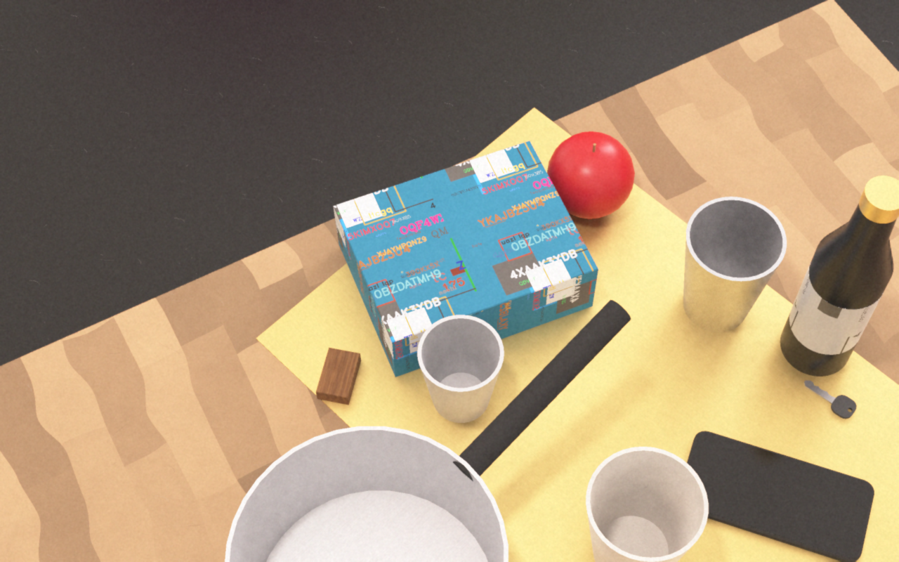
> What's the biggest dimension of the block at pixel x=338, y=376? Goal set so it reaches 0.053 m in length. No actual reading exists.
about 0.046 m
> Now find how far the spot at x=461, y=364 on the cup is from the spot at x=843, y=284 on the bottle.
about 0.318 m
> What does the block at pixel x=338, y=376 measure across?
about 0.029 m
